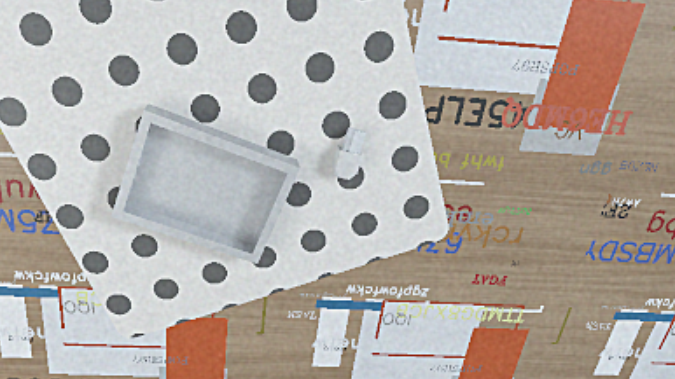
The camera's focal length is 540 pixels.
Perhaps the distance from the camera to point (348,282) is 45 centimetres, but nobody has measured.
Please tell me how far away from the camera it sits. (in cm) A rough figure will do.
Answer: 43 centimetres or so.
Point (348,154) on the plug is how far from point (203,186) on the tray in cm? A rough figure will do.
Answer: roughly 10 centimetres
